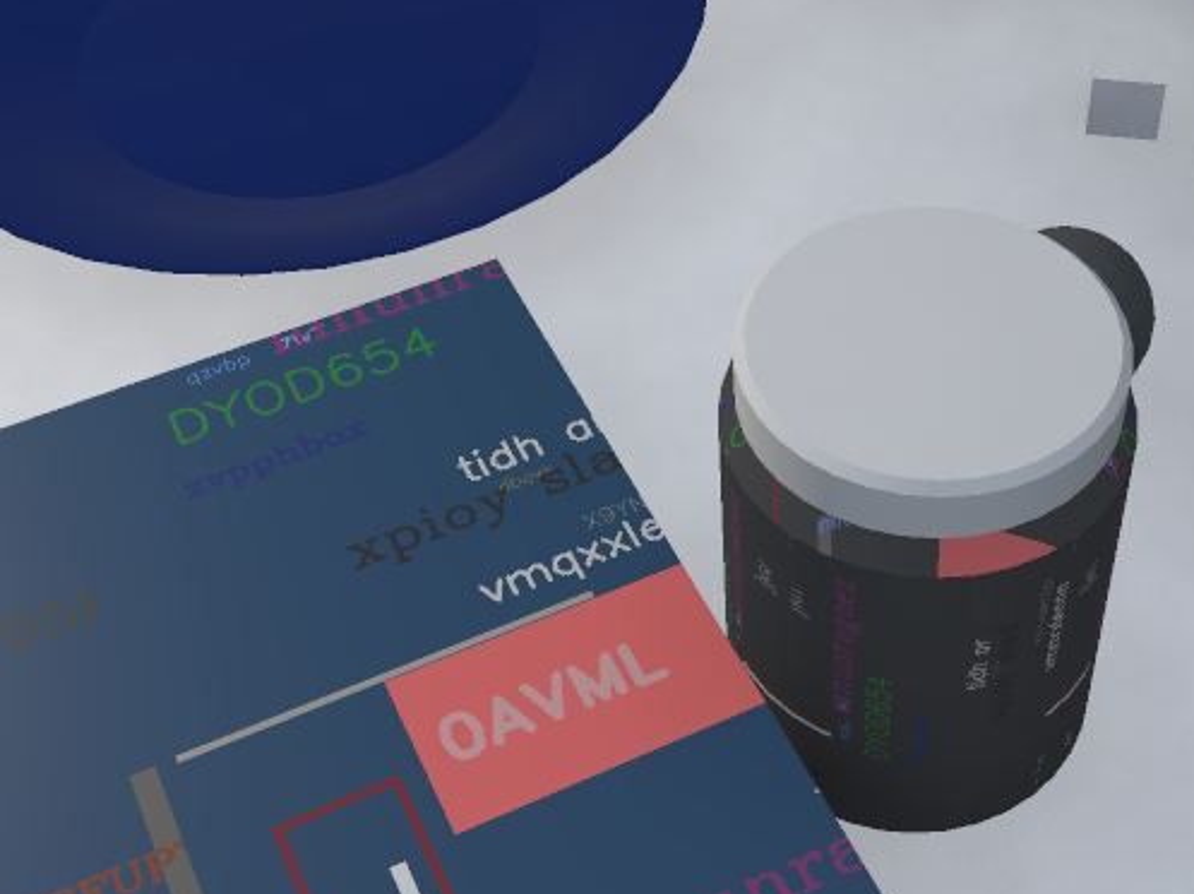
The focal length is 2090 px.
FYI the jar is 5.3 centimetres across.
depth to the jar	25.6 centimetres
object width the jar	5.3 centimetres
